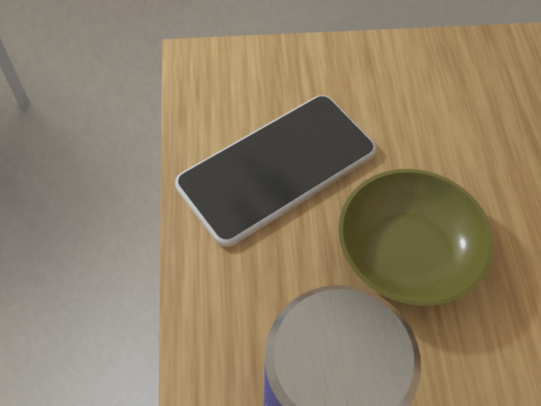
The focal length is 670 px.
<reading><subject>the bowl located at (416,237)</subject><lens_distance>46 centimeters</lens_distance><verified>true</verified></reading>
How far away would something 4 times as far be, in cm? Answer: 184 centimetres
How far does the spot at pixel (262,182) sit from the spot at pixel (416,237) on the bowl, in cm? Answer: 11.4 centimetres
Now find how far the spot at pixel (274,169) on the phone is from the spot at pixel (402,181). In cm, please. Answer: 9.2 centimetres
